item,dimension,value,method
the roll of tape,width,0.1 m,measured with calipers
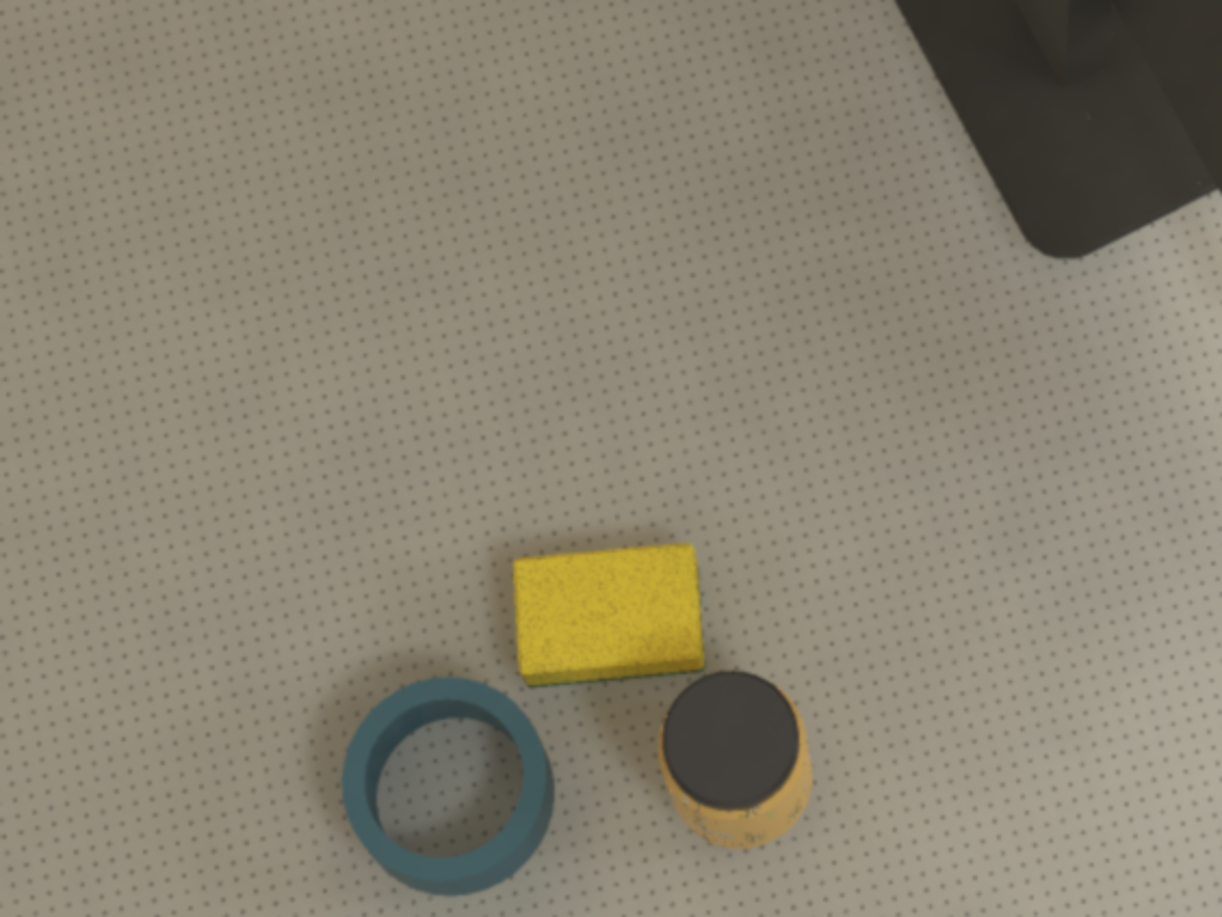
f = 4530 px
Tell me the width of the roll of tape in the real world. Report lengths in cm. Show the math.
True size ≈ 10.0 cm, as given
No estimate is needed, so the answer is 10.0 cm.
